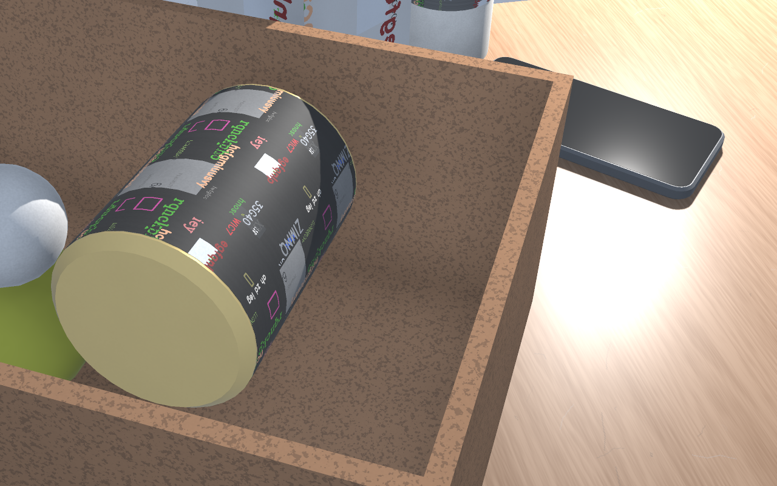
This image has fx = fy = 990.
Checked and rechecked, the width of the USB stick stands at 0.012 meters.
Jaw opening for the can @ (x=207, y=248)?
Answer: ~0.072 meters
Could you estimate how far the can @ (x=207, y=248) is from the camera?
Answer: ~0.308 meters
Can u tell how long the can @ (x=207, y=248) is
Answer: ~0.126 meters
